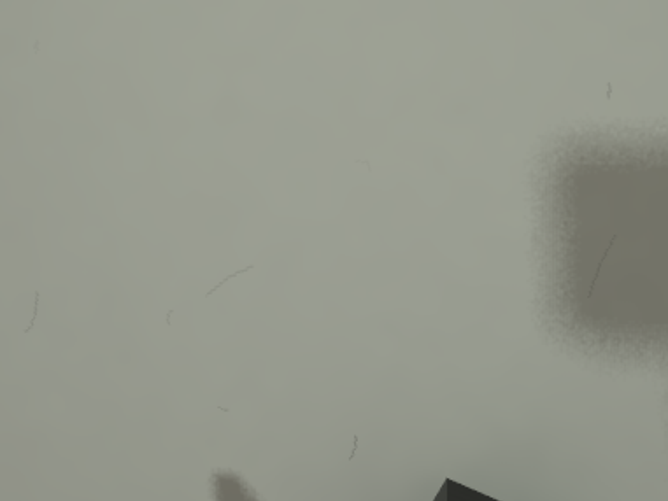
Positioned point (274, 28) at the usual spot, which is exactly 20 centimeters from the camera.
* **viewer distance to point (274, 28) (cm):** 20
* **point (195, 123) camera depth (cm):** 21
